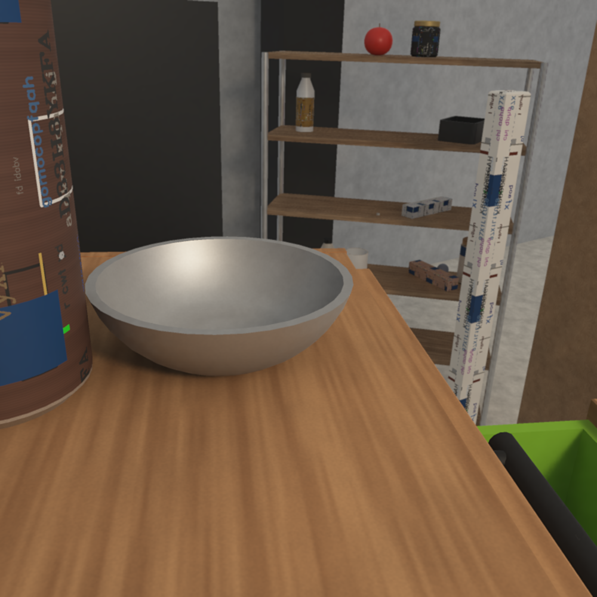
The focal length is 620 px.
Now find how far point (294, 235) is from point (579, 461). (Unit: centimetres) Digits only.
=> 227.8
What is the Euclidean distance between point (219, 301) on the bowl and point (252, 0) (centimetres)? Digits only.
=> 253.1
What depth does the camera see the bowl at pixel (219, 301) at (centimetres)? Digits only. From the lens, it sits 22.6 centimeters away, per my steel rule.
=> 22.6
